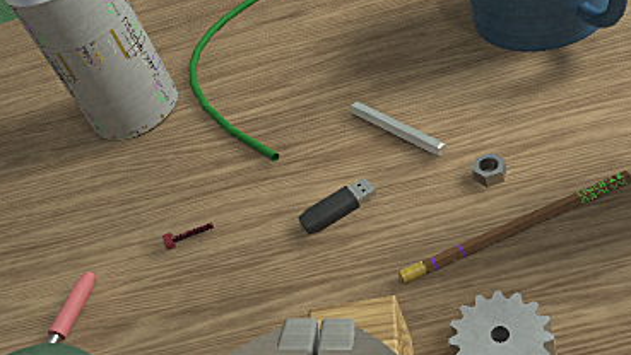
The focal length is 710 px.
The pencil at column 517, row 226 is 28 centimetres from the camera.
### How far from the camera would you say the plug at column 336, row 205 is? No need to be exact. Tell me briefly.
31 centimetres from the camera.

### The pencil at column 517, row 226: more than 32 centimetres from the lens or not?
No

